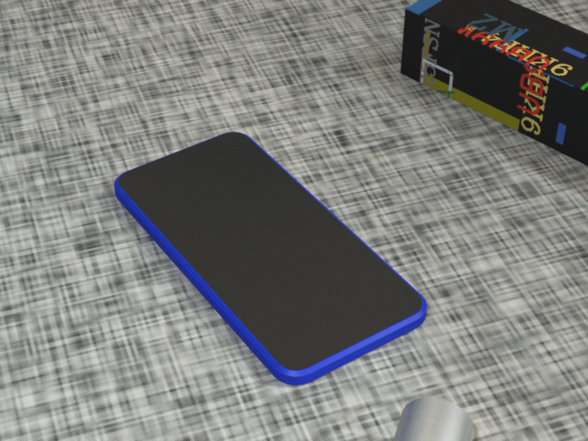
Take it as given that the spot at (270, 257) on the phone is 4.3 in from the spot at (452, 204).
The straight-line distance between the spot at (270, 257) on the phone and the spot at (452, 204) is 4.3 in.
